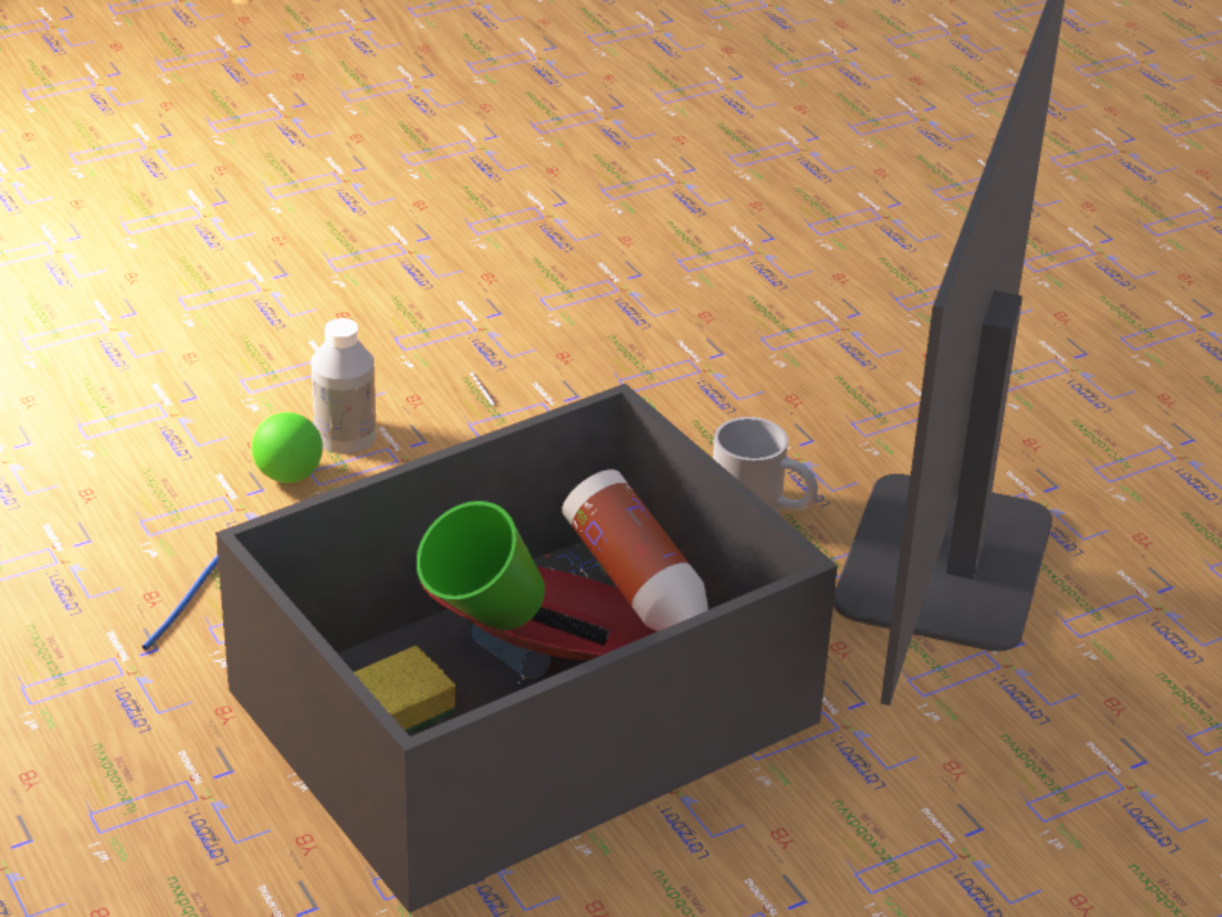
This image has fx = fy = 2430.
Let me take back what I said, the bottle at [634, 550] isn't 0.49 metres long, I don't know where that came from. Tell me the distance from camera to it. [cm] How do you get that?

True span ≈ 14.8 cm
Edge pixels: (583, 481), (685, 618)
Span in the image = sqrt((685 - 583)^2 + (618 - 481)^2) = 171 px
Distance from the camera = focal length * true span / span in the image = 2430 * 14.8 / 171 = 210.3 cm
